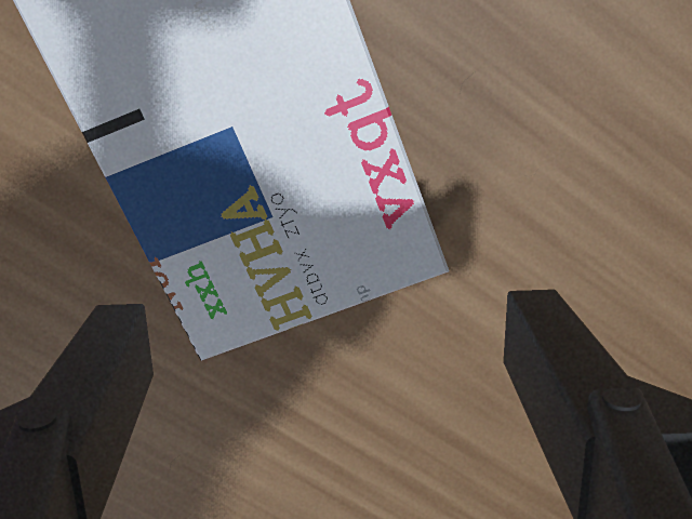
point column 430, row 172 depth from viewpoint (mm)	233
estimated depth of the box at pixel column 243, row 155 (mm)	197
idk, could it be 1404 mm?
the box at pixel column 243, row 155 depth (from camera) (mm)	197
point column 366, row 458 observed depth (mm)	271
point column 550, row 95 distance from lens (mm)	226
